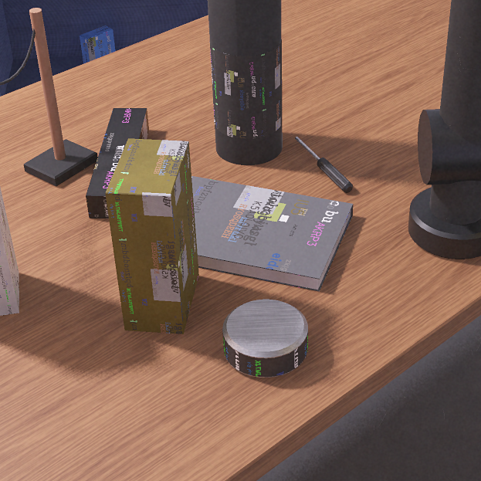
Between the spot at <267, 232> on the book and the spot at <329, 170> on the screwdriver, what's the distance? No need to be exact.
approx. 6 inches
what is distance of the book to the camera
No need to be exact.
approx. 44 inches
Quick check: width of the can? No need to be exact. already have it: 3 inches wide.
3 inches
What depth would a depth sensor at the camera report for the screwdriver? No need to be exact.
approx. 45 inches
